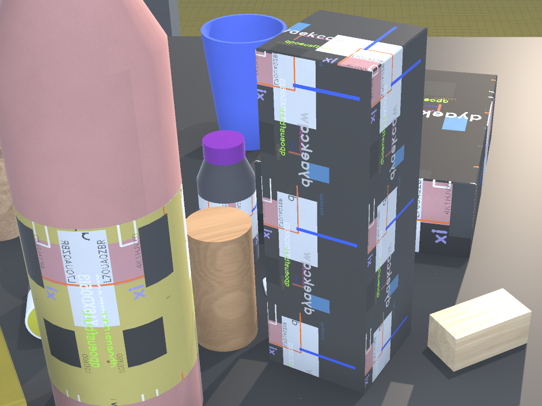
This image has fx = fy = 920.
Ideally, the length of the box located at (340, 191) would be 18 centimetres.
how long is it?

22.4 centimetres.

